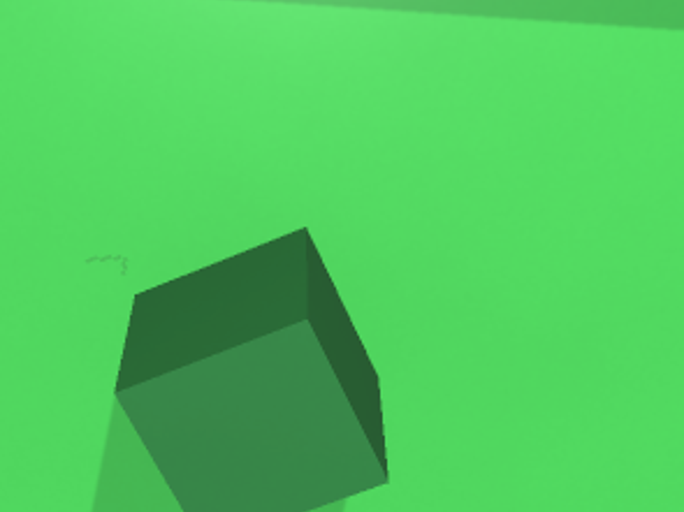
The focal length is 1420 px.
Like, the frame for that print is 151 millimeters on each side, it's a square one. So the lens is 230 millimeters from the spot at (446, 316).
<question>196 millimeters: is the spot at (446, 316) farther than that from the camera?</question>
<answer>yes</answer>
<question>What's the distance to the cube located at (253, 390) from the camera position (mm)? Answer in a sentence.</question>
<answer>That's 200 millimeters.</answer>
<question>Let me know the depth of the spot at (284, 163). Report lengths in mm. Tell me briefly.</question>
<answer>217 millimeters from the camera.</answer>
